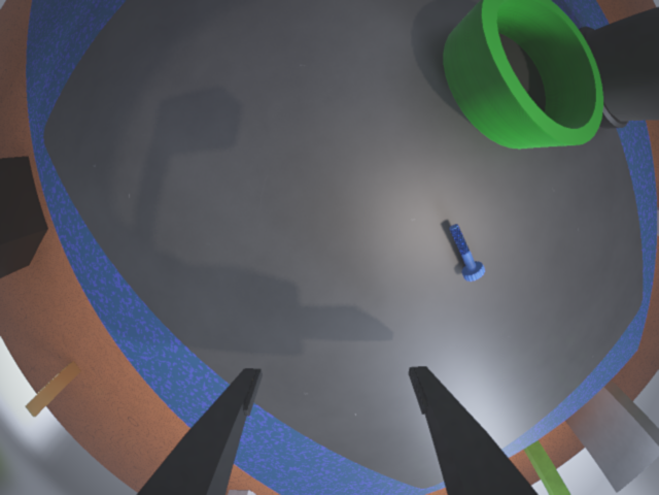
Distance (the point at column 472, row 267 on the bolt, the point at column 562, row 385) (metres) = 0.242
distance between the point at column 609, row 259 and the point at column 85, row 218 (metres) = 0.459
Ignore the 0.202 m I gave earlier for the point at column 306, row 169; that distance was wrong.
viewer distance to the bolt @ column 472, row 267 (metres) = 0.138
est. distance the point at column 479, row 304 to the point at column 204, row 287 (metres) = 0.183
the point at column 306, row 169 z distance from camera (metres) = 0.135
